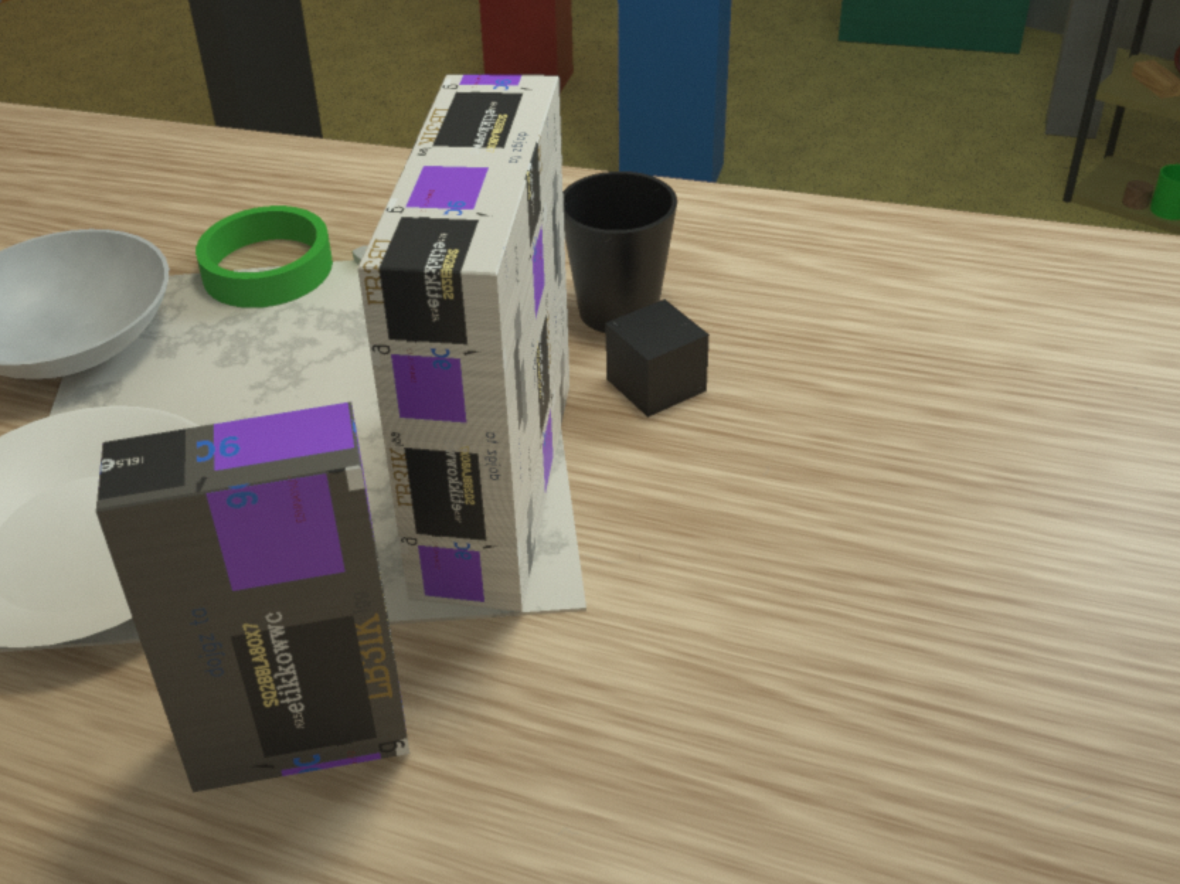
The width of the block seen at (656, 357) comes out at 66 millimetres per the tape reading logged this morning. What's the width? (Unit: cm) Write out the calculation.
True size = 6.6 cm (your figure)
There's nothing to calculate: the width is 6.6 cm.
